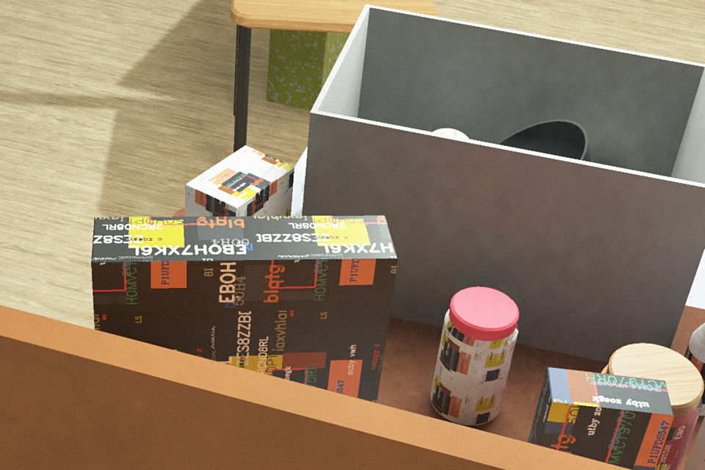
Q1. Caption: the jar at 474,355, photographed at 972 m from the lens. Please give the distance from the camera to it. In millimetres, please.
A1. Roughly 972 millimeters. The 972 m figure must have the wrong number or unit.

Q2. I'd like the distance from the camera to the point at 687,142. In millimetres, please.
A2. Its depth is about 1204 millimeters.

